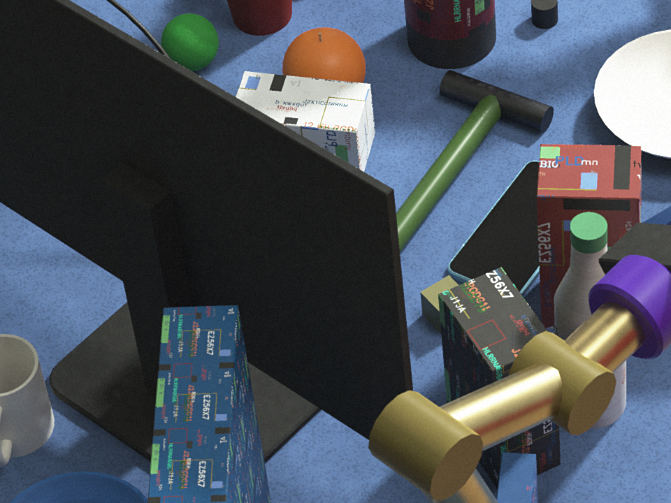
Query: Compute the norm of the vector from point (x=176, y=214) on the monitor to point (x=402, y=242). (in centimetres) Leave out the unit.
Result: 33
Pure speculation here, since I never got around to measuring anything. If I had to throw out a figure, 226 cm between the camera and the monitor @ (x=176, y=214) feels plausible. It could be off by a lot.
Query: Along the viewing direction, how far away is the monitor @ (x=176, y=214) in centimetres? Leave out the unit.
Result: 220
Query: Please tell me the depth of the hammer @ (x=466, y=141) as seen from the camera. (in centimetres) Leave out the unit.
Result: 254
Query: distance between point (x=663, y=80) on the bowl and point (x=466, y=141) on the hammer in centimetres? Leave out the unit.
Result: 21
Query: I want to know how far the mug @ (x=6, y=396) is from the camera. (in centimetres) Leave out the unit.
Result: 231
